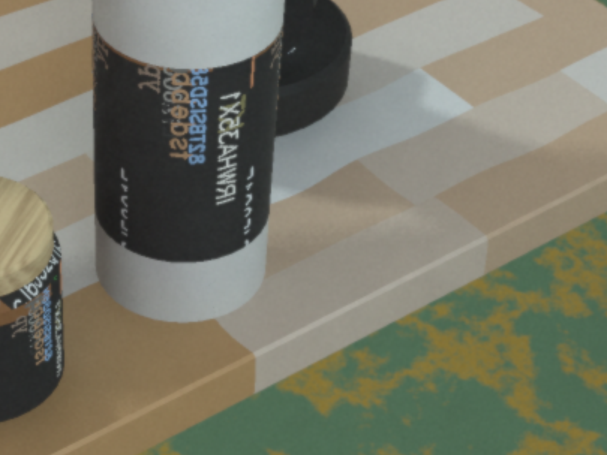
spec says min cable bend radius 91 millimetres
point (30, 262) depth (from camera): 797 millimetres
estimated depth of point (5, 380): 825 millimetres
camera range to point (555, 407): 2103 millimetres
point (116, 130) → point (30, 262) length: 84 millimetres
